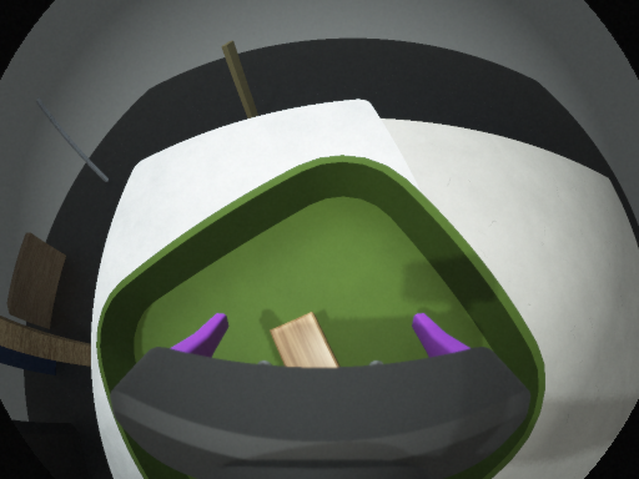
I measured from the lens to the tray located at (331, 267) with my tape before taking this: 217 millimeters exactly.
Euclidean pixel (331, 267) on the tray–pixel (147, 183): 384 millimeters.
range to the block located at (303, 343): 166 millimeters.
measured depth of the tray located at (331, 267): 217 millimeters.
